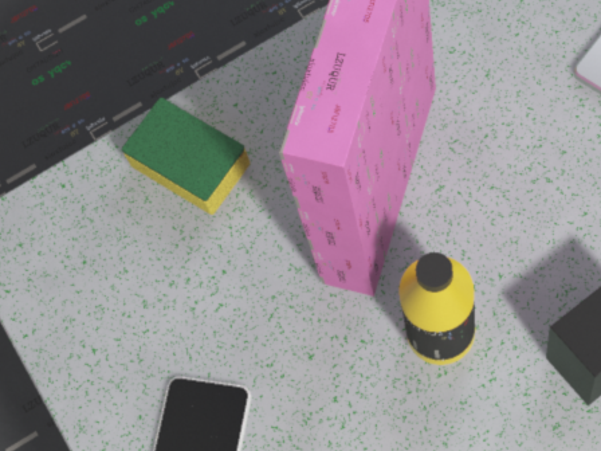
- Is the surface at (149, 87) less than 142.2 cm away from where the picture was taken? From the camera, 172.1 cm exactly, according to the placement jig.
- Nope
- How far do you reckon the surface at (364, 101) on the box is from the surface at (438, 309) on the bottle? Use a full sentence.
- The segment joining the surface at (364, 101) on the box and the surface at (438, 309) on the bottle has a length of 16.1 cm.
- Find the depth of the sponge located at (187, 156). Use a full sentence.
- The camera sees the sponge located at (187, 156) at a depth of 108 cm.
